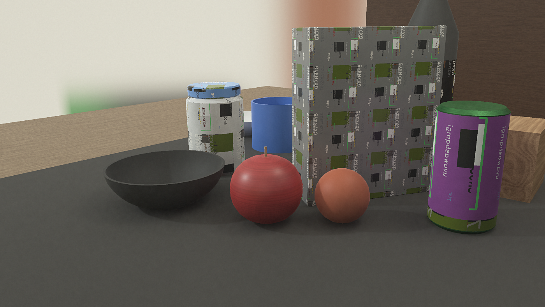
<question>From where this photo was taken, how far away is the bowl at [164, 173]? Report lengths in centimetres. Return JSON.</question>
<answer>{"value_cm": 57.6}</answer>
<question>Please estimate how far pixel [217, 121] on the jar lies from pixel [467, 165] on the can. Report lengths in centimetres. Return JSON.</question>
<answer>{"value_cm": 31.4}</answer>
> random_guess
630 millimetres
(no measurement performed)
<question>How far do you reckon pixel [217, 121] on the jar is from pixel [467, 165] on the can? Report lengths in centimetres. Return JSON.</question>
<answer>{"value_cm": 31.4}</answer>
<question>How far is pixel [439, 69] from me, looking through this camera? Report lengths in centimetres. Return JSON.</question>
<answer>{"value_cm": 50.7}</answer>
